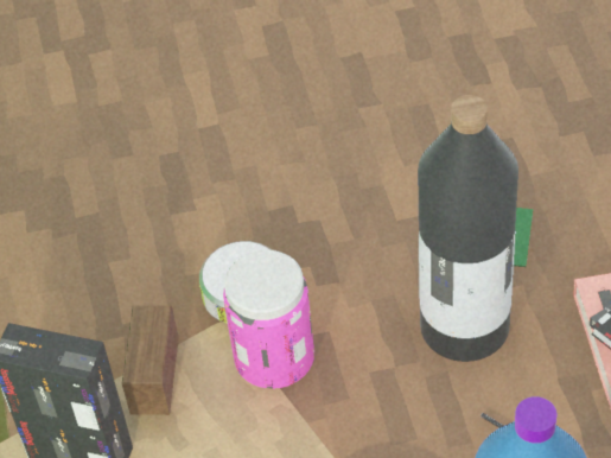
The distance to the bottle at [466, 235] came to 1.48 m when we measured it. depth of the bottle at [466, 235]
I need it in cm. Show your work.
Depth = 148.0 cm (given)
No estimate is needed, so the answer is 148.0 cm.
